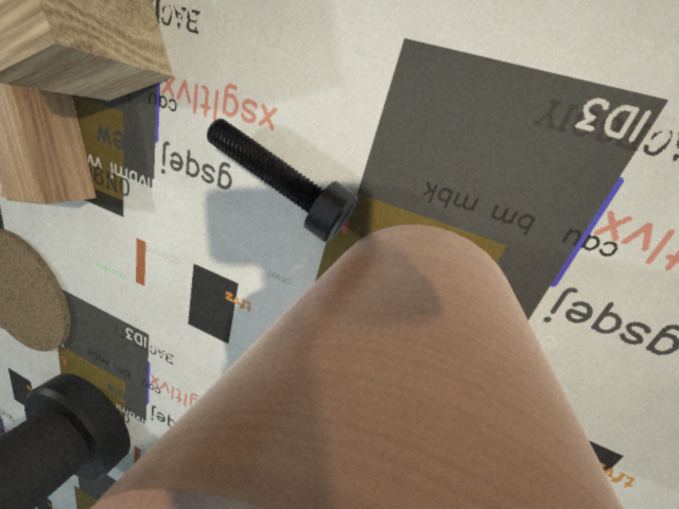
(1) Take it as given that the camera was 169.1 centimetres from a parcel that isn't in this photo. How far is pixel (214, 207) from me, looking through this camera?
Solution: 15.2 centimetres
